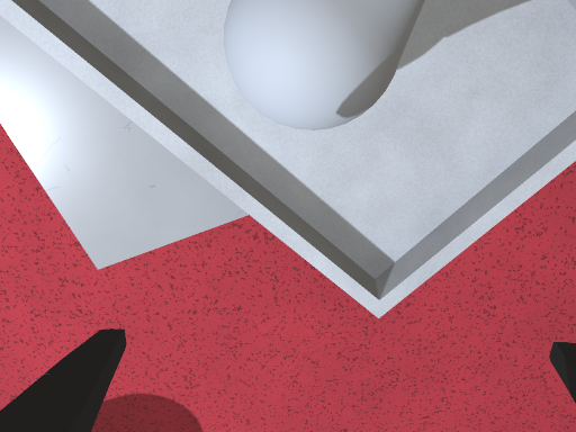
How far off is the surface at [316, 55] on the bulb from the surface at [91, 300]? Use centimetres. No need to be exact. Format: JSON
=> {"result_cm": 17}
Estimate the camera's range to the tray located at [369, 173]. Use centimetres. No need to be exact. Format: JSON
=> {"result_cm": 22}
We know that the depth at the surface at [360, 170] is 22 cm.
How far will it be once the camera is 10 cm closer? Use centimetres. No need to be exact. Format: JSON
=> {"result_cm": 12}
